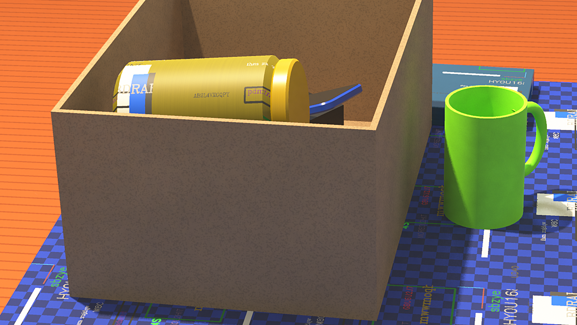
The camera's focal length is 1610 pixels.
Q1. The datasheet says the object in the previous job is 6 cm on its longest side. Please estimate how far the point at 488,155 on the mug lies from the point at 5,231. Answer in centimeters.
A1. 168

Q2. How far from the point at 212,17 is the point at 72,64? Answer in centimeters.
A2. 205

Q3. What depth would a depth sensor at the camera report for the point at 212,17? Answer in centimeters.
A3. 162

